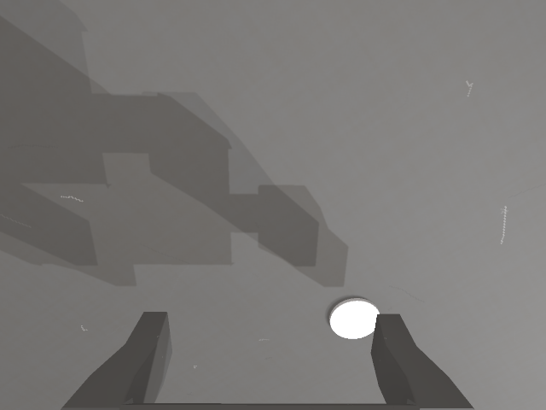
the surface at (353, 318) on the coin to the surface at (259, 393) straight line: 66 millimeters.
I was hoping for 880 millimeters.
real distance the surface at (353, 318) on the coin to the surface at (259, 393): 66 millimeters.
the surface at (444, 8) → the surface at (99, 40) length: 109 millimeters.
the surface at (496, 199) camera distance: 169 millimeters.
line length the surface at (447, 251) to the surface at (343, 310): 51 millimeters.
